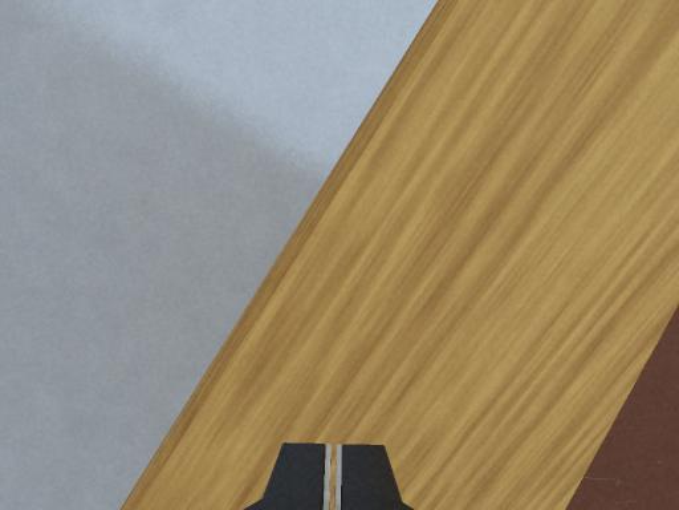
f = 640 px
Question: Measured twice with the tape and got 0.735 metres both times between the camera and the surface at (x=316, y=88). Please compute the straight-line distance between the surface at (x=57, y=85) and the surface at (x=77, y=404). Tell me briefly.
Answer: Straight-line distance, the surface at (x=57, y=85) to the surface at (x=77, y=404): 0.417 metres.

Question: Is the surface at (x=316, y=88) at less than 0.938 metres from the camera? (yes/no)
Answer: yes

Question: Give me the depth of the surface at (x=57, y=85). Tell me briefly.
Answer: Measured from the camera, the surface at (x=57, y=85) is 0.731 metres away.

